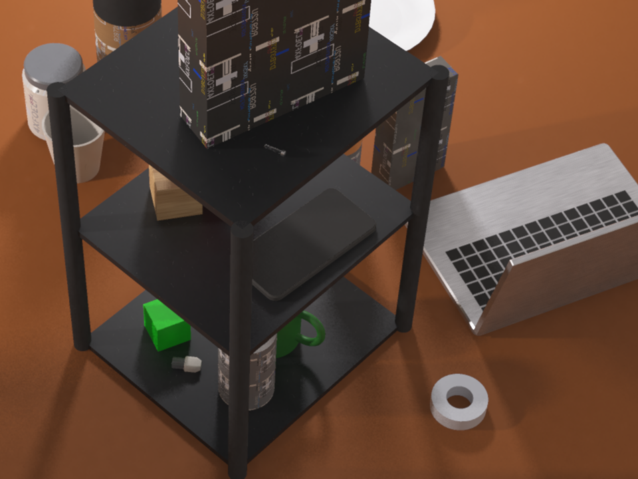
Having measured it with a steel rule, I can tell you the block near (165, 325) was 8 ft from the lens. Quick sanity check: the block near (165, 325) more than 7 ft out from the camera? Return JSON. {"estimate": true}
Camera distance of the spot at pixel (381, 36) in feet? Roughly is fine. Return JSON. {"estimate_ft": 7}
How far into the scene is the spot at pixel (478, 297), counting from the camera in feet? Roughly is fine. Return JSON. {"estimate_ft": 8}
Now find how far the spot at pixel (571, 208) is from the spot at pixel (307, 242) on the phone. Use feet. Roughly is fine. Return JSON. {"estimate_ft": 2}
